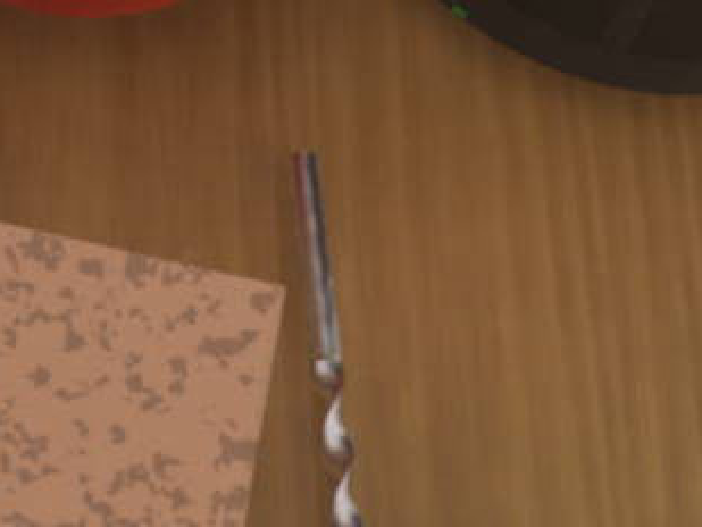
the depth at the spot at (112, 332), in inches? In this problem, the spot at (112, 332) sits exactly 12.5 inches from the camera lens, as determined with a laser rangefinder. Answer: 12.5 inches.
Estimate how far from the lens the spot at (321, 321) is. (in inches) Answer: Depth: 15.5 inches.
